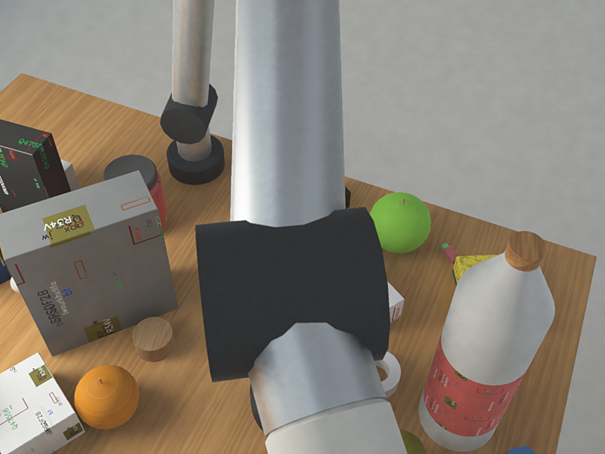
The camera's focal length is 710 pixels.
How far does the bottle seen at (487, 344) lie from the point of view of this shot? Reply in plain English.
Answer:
Depth: 24.4 in.
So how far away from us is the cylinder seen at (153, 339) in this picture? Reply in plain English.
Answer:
Around 33 in.
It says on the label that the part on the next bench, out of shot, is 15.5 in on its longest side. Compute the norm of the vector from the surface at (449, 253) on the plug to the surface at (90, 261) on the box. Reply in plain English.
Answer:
Estimated: 18.4 in.
